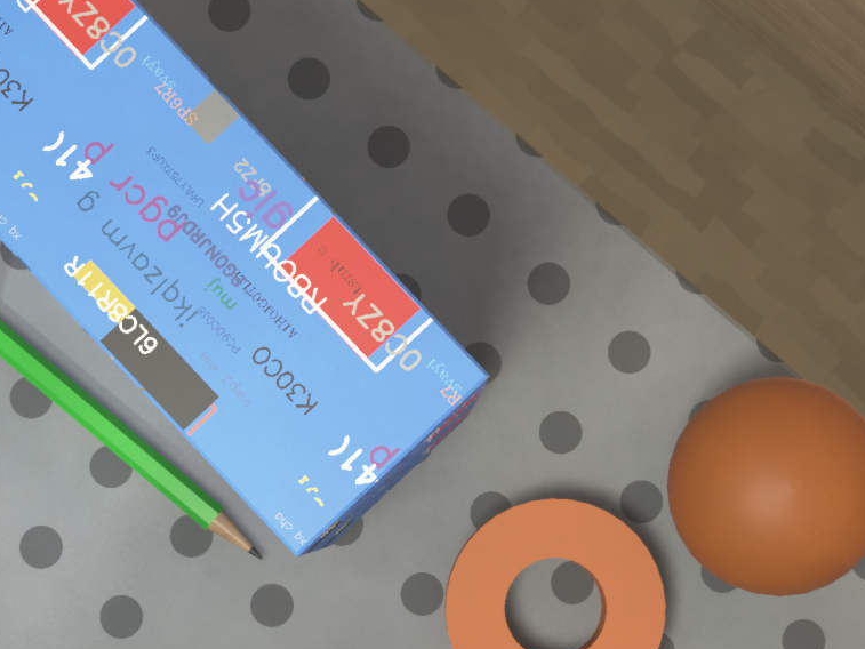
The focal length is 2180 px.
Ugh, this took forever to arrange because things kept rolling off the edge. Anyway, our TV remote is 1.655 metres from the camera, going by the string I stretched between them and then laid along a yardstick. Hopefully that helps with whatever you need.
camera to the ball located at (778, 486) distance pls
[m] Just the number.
0.636
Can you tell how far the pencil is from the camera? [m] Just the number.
0.695
